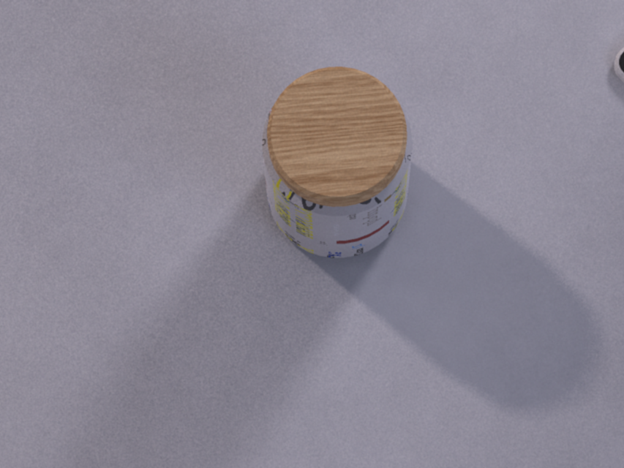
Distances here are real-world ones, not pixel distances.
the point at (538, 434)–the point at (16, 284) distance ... 0.29 m
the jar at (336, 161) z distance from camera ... 1.33 m
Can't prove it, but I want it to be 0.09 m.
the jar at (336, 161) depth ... 1.33 m
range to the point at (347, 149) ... 1.33 m
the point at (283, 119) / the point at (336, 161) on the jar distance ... 0.03 m
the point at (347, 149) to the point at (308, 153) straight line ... 0.02 m
